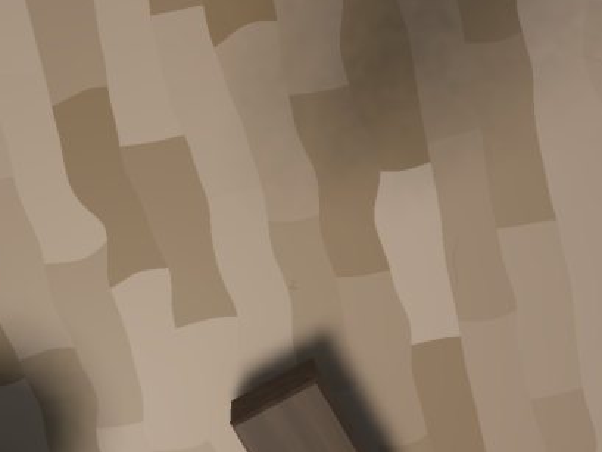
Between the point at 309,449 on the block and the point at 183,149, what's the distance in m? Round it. 0.13 metres
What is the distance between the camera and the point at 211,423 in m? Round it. 0.27 metres
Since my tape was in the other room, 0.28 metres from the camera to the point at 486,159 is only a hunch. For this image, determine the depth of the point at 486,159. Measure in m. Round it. 0.26 metres
